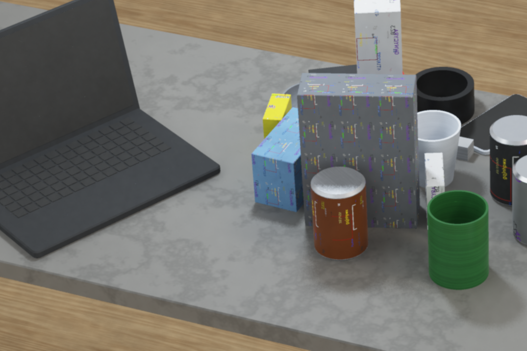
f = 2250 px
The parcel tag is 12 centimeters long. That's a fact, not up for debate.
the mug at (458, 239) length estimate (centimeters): 13
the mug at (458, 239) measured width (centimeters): 8
